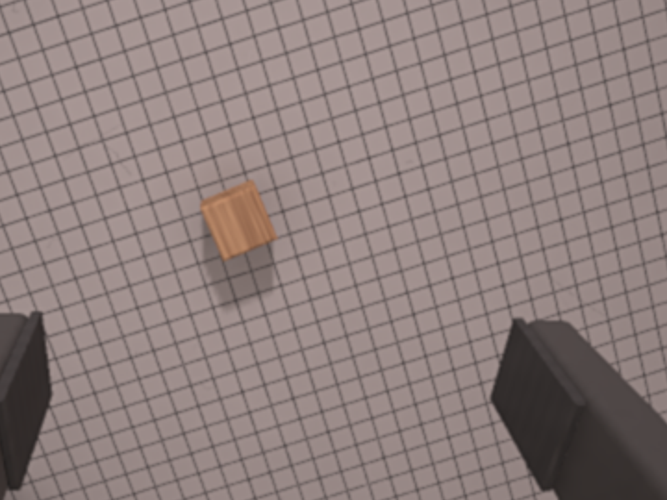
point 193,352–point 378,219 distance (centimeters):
10.4
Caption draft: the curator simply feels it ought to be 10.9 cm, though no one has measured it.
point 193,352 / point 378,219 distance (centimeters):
10.4
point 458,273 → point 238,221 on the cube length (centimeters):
10.9
